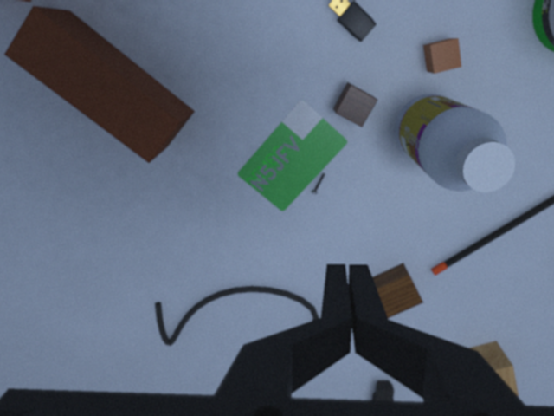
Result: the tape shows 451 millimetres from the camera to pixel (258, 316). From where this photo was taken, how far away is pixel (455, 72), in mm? 364 millimeters
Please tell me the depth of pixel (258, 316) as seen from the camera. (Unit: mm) 451 millimeters
